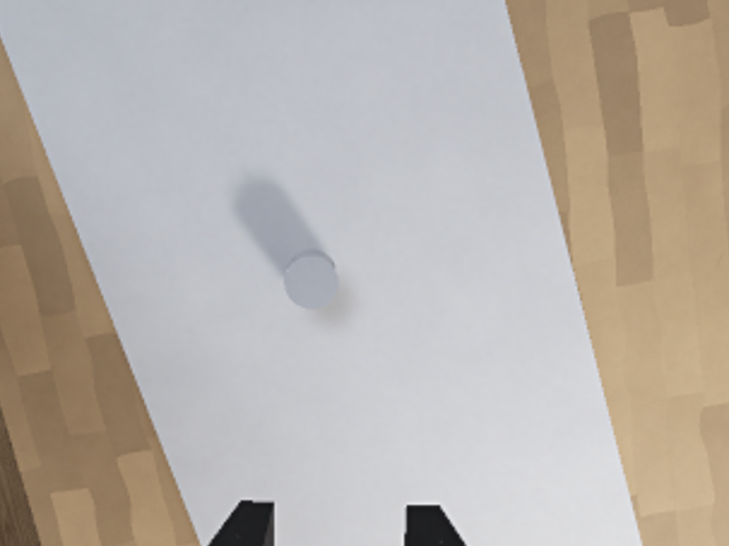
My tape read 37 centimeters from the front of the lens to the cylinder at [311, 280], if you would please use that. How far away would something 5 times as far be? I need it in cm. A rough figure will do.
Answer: 185 centimeters
